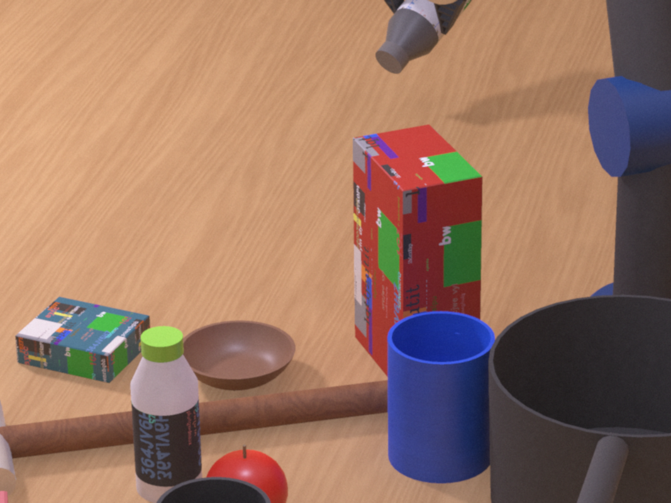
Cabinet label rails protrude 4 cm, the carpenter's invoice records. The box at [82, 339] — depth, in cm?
203 cm

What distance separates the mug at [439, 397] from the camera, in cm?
185 cm

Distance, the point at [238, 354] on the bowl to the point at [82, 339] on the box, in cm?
12 cm

